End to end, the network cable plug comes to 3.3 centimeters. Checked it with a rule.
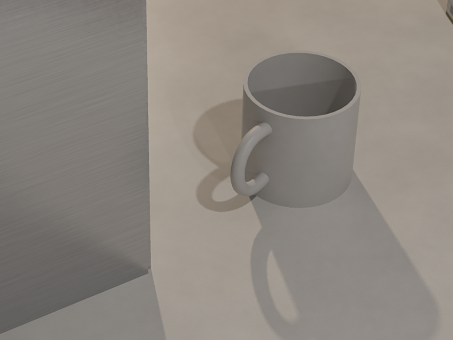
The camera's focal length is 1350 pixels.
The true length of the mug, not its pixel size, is 11.5 centimeters.
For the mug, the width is 8.1 centimeters.
